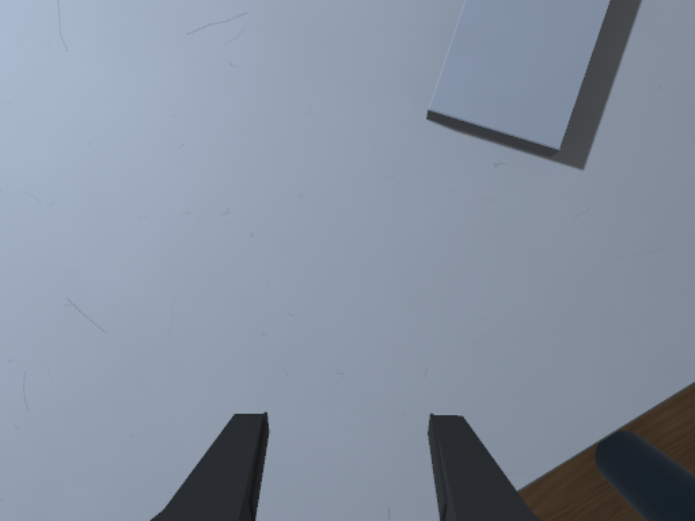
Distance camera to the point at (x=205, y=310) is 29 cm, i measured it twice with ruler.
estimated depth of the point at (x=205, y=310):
29 cm
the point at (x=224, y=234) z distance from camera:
29 cm
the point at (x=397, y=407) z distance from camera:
28 cm
